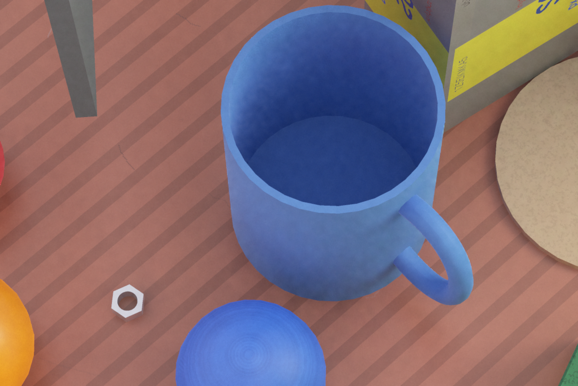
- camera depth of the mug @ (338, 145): 0.96 m
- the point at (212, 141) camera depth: 0.97 m
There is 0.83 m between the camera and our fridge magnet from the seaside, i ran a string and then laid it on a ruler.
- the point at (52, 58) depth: 0.98 m
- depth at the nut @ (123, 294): 0.94 m
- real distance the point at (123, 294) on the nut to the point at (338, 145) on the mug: 0.11 m
